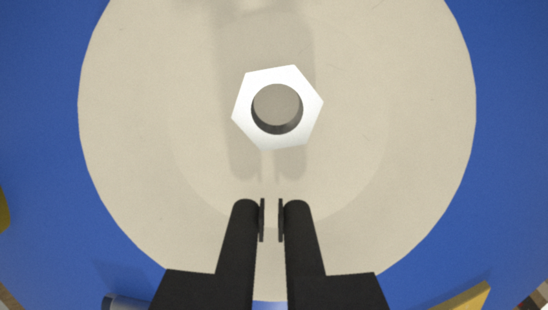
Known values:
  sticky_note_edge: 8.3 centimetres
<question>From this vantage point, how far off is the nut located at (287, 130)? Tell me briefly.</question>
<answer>10.4 centimetres or so.</answer>
